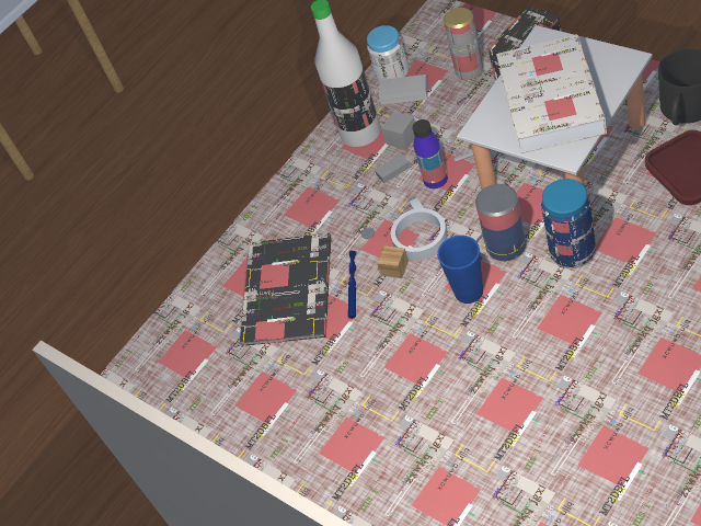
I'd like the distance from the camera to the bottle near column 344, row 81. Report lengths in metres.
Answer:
2.1 m.
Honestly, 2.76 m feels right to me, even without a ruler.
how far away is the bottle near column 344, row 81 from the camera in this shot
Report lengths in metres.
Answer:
2.1 m.
